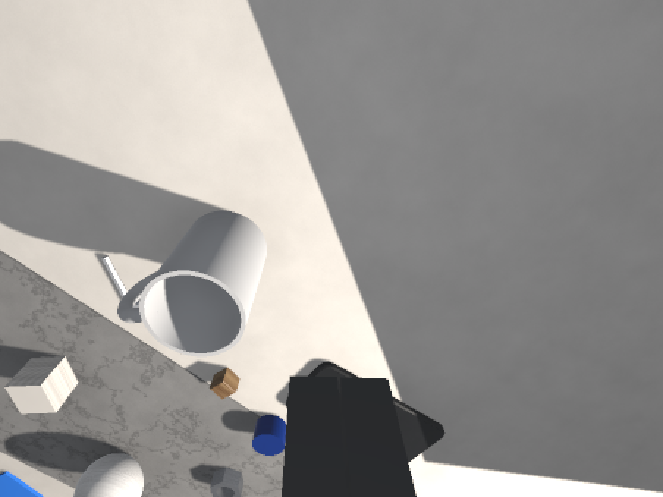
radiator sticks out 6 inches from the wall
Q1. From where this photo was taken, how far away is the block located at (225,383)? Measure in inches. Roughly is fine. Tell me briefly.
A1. 14 inches from the camera.

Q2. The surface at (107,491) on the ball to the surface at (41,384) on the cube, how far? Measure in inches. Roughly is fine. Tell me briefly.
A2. About 5 inches apart.

